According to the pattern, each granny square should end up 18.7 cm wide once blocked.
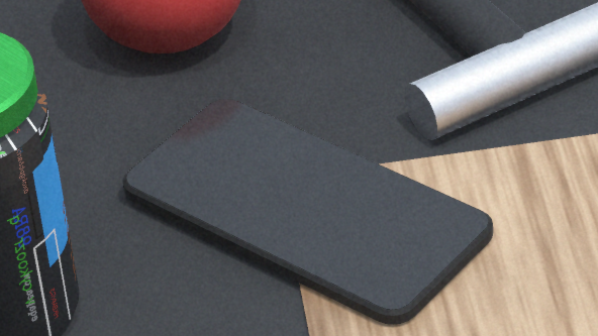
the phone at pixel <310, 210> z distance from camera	103.2 cm
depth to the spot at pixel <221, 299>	100.9 cm
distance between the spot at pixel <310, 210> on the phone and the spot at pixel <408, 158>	6.1 cm
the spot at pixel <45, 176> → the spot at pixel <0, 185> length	2.4 cm
